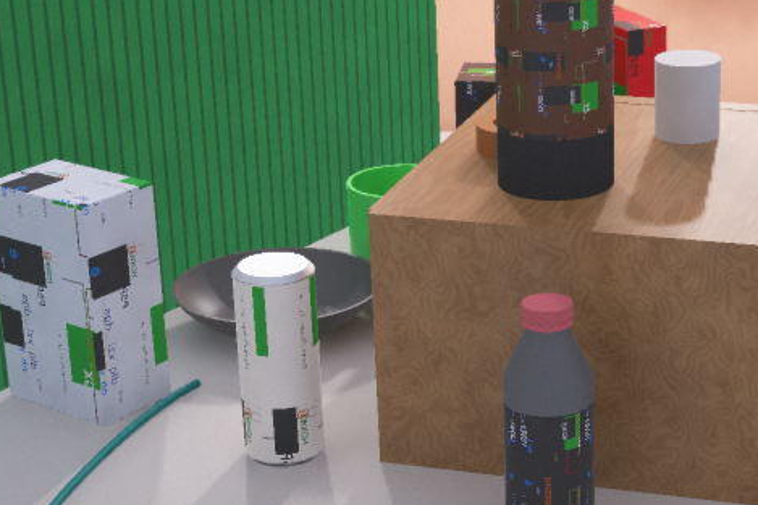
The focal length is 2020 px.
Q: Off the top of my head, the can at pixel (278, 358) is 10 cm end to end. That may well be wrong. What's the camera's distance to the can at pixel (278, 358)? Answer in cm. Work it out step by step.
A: True span ≈ 14.0 cm
Endpoints: (272, 252), (284, 466)
Span in pixels = sqrt((284 - 272)^2 + (466 - 252)^2) = 214 px
Distance from the camera = focal length * true span / span in pixels = 2020 * 14.0 / 214 = 132.1 cm
